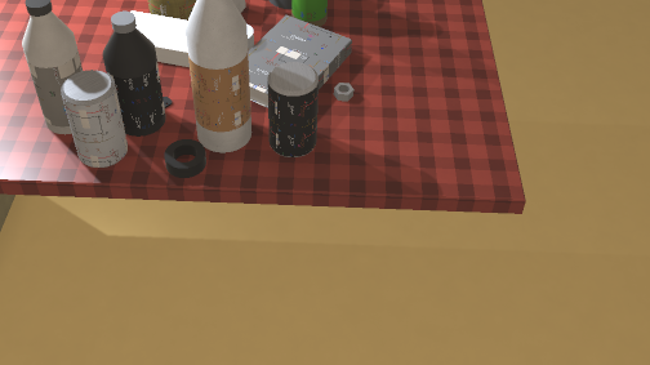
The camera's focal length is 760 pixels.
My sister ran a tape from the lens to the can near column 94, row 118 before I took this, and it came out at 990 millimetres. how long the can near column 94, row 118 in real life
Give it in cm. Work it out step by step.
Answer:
Distance from the camera = 99.0 cm (as stated)
Endpoints: (83, 71), (107, 166)
Apparent span = √((107 - 83)² + (166 - 71)²) = 98 px
Physical span = distance from the camera × apparent span / focal length = 99.0 × 98 / 760 = 12.8 cm
